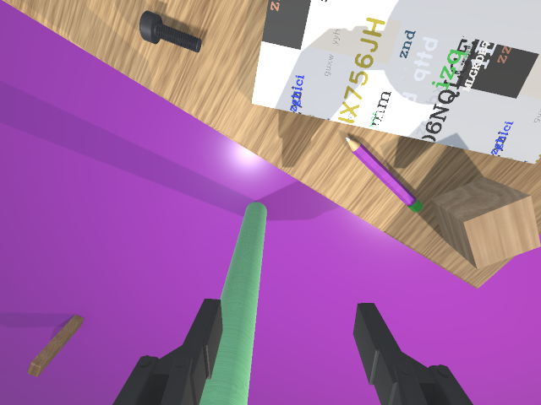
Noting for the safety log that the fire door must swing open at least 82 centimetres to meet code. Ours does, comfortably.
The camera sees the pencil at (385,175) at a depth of 22.7 centimetres.
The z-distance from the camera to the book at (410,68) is 19.6 centimetres.
